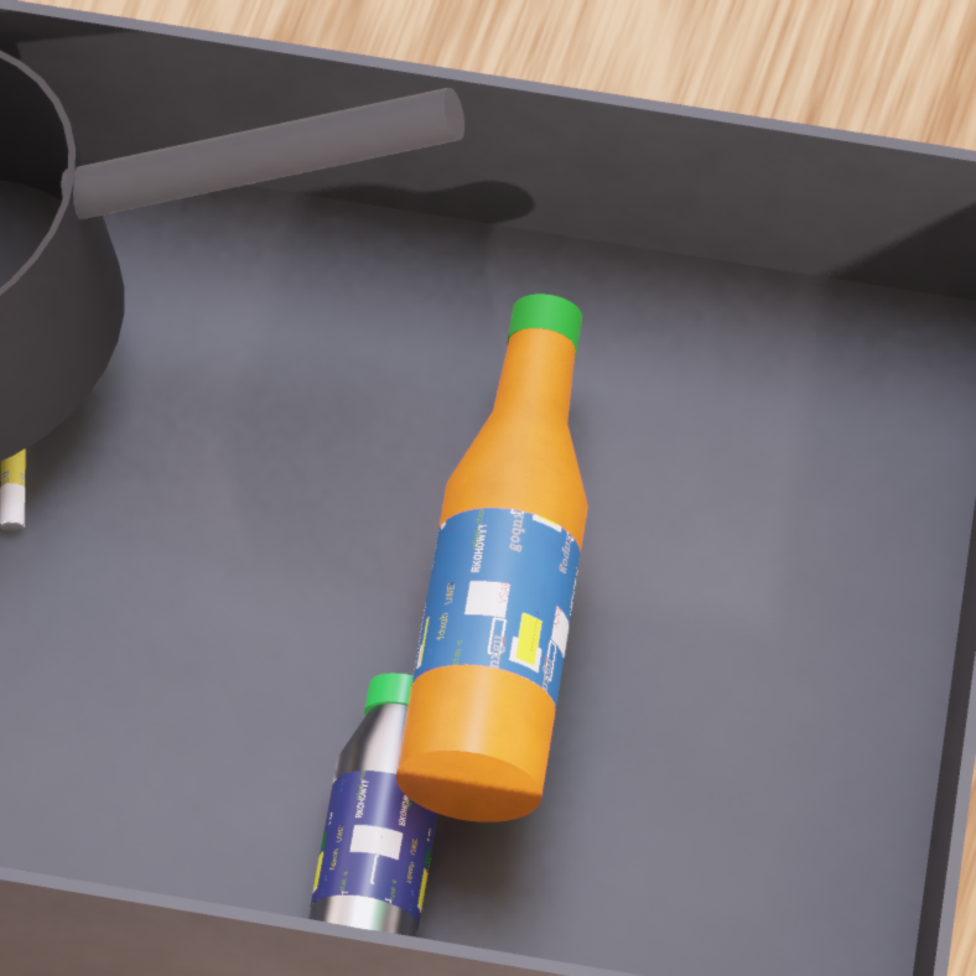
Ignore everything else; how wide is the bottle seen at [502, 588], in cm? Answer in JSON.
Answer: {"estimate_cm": 6}
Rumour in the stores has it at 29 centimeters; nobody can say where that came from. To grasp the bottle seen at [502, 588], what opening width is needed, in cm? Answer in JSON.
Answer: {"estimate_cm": 6}
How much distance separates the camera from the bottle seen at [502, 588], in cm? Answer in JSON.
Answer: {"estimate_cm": 243}
